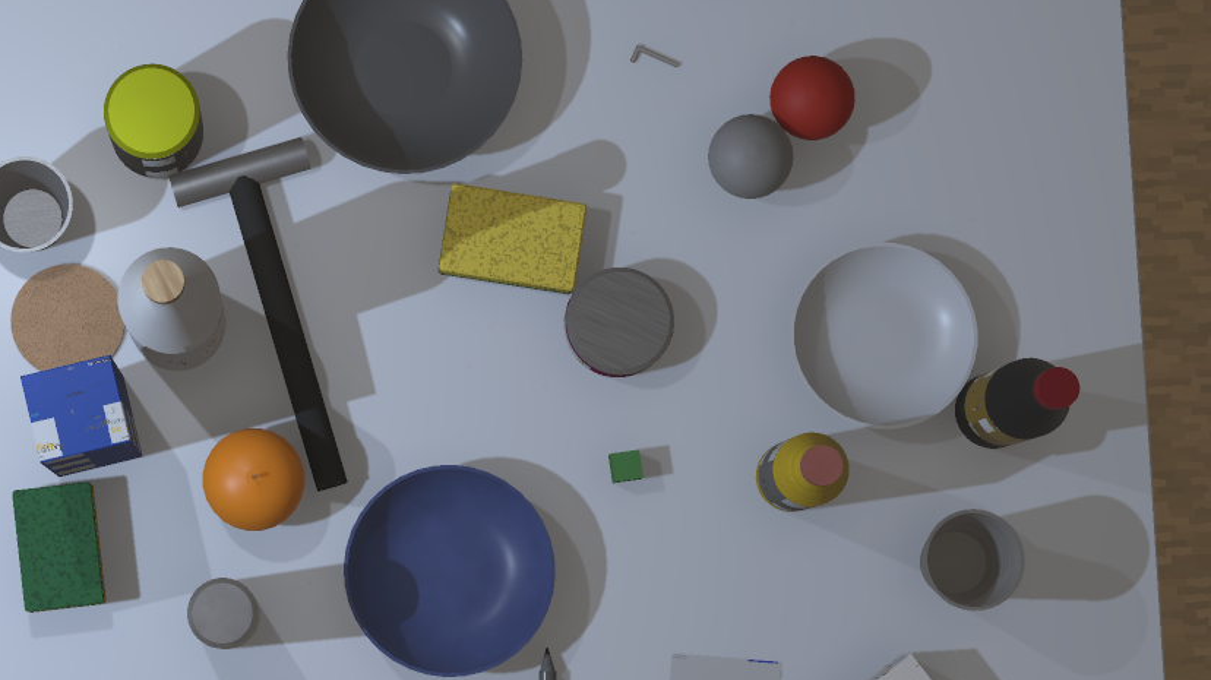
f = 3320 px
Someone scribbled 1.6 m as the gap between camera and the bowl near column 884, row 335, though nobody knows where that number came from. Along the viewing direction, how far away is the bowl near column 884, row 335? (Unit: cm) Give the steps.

Physical span ~ 14.6 cm
Edge pixels: (790, 336), (976, 336)
Apparent span = 976 - 790 = 186 px
Depth = focal length * physical span / apparent span = 3320 * 14.6 / 186 = 260.6 cm
